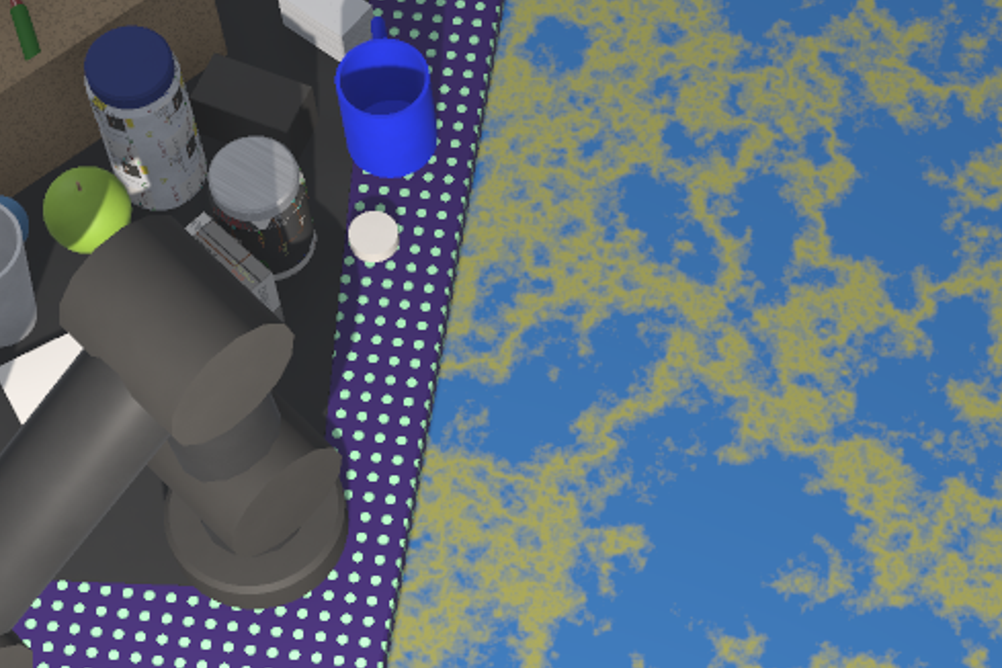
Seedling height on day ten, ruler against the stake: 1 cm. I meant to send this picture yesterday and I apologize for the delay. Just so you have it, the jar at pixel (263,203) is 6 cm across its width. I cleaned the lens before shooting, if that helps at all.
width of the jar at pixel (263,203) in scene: 6 cm.
